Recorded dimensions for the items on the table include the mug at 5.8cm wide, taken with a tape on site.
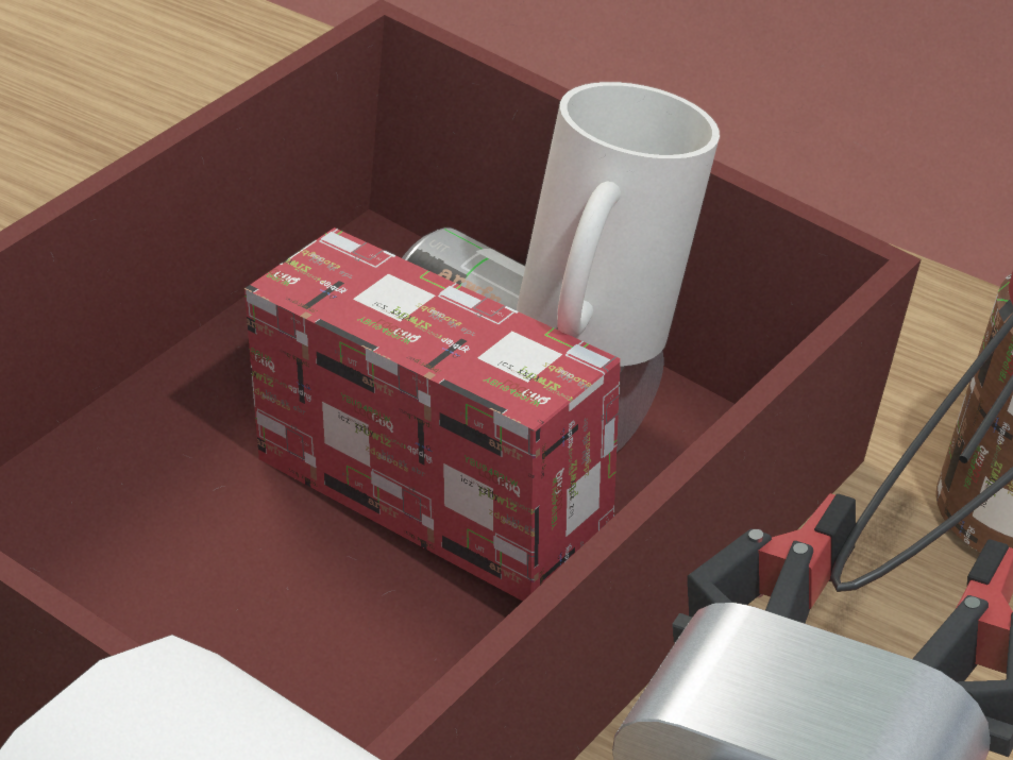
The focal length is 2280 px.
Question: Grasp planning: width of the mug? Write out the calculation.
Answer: Actual size = 5.8 cm (from the question)
So the width is 5.8 cm.
